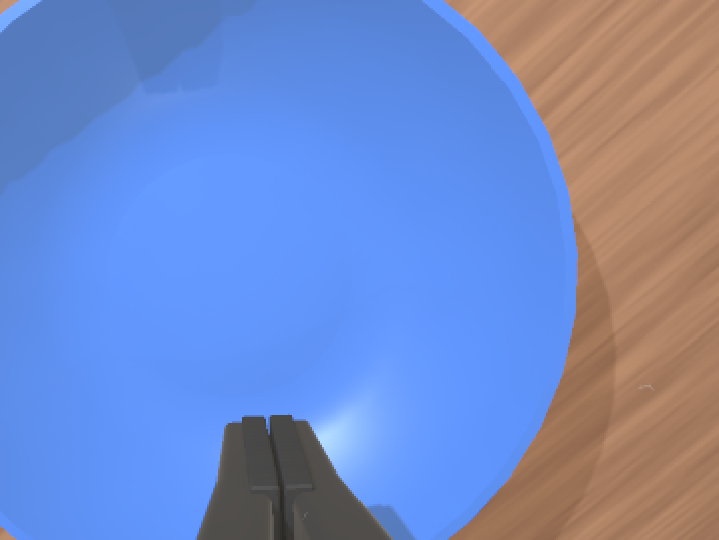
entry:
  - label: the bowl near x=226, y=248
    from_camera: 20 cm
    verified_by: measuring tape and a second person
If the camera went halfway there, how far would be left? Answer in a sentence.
It works out to 10 cm.

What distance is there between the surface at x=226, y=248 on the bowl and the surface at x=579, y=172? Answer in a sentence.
A straight line from the surface at x=226, y=248 on the bowl to the surface at x=579, y=172 would be 9.8 cm long.

